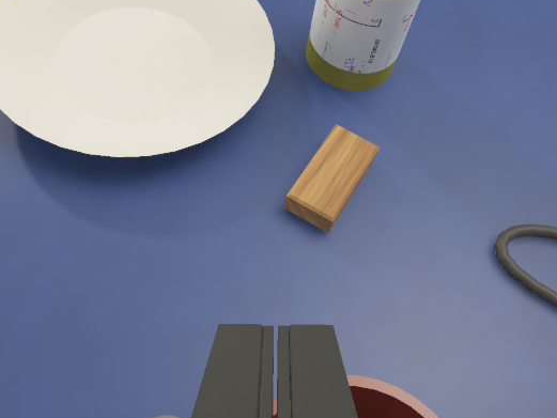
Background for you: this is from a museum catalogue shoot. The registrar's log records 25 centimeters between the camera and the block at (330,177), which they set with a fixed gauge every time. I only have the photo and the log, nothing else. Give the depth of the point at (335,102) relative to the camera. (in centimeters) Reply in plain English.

The point at (335,102) has a depth from the camera of 28.7 centimeters.

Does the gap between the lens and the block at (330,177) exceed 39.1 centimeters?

no

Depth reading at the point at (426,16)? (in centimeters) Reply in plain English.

The distance between the lens and the point at (426,16) is 32.6 centimeters.

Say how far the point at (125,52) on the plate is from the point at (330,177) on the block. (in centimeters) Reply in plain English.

A string stretched from the point at (125,52) on the plate to the point at (330,177) on the block would measure 11.9 centimeters.

